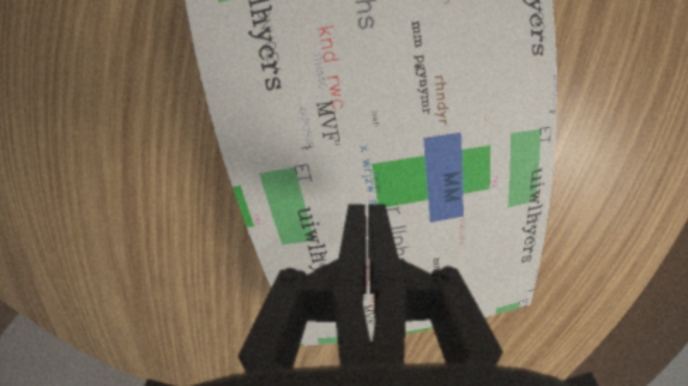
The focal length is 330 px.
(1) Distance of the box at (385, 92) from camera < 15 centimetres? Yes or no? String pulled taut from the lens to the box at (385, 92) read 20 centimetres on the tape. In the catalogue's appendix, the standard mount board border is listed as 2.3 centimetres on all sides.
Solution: No.
